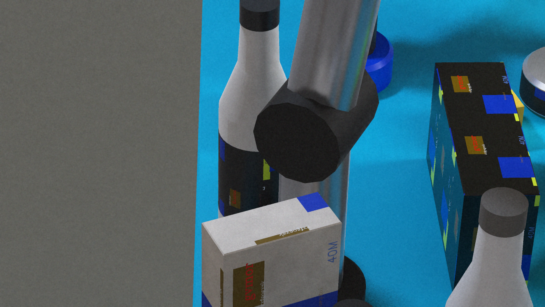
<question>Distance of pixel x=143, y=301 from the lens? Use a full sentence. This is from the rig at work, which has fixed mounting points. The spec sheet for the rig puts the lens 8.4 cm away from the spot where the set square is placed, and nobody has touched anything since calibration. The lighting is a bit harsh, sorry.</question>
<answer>The z-distance from the camera to pixel x=143, y=301 is 270.5 cm.</answer>
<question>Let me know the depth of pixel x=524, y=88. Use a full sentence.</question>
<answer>The range from the camera to pixel x=524, y=88 is 156.8 cm.</answer>
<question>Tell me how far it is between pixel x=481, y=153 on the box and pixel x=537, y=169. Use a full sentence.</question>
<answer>Measured in 3D, the distance from pixel x=481, y=153 on the box to pixel x=537, y=169 is 16.8 cm.</answer>
